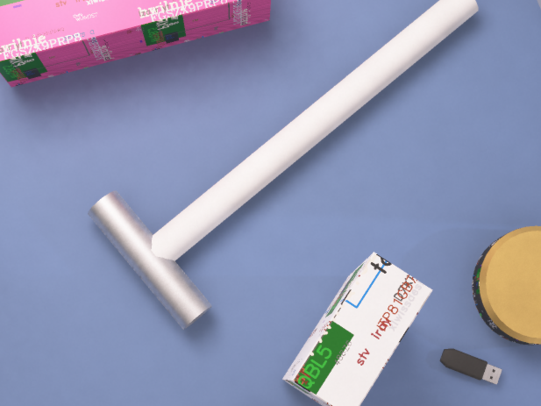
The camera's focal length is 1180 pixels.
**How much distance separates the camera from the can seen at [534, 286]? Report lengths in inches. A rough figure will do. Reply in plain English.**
Close to 33 in.

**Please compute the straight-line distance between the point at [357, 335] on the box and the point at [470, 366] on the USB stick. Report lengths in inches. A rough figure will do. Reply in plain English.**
Estimated: 8 in.

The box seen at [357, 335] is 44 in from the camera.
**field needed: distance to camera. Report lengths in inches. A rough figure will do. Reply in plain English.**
That's 44 in.

